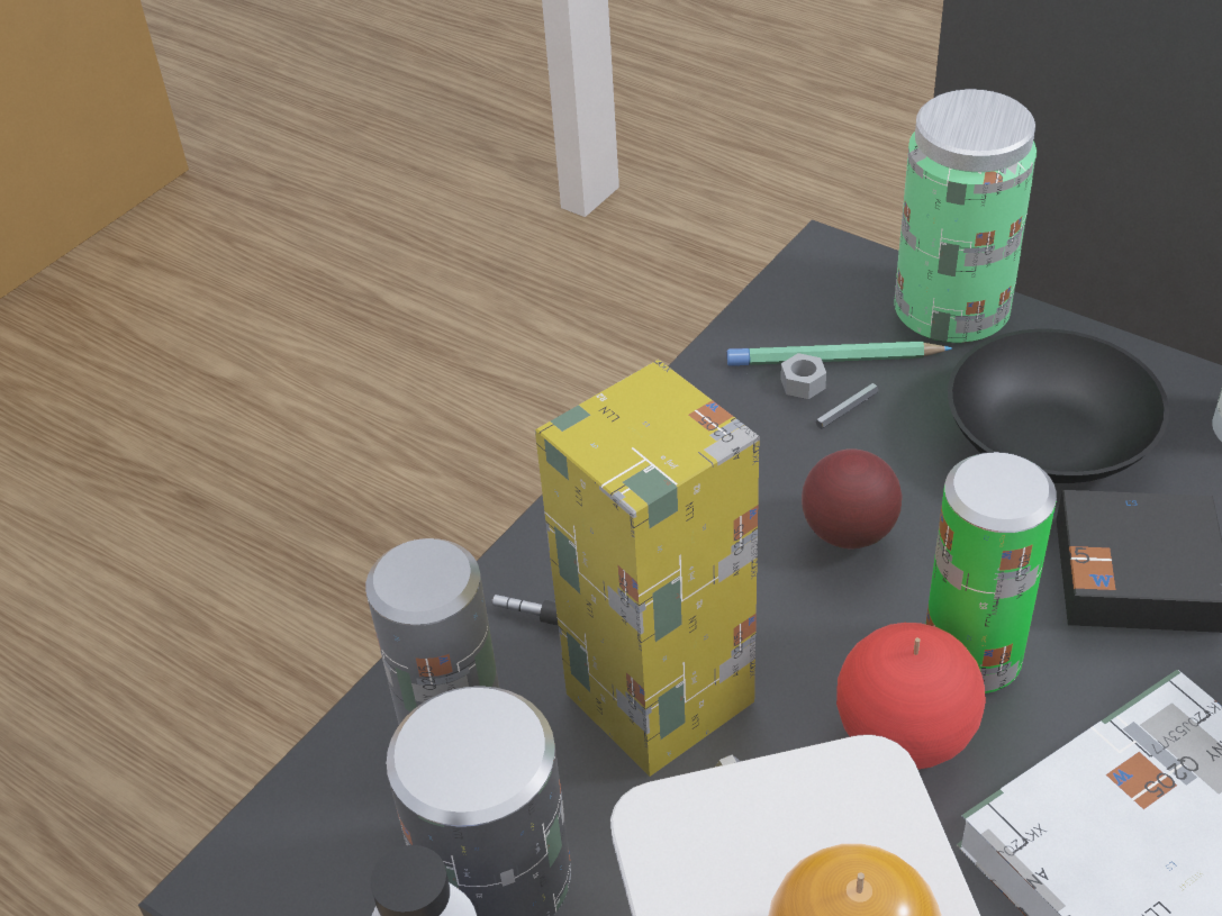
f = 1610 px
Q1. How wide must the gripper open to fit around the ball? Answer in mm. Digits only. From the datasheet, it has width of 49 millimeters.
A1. 49

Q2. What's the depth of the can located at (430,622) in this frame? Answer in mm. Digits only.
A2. 650

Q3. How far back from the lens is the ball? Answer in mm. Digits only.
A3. 791

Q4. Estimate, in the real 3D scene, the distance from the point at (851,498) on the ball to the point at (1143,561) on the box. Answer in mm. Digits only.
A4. 145

